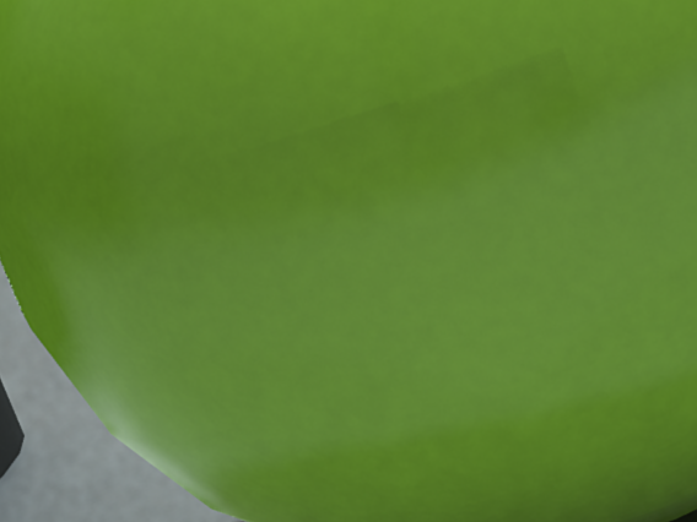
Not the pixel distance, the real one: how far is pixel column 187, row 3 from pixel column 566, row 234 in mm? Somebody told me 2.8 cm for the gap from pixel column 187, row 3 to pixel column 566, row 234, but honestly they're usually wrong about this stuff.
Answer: 24 mm
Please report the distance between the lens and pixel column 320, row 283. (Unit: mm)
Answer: 113 mm
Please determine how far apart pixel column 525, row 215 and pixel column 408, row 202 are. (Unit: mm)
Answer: 6 mm
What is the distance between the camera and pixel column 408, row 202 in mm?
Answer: 110 mm
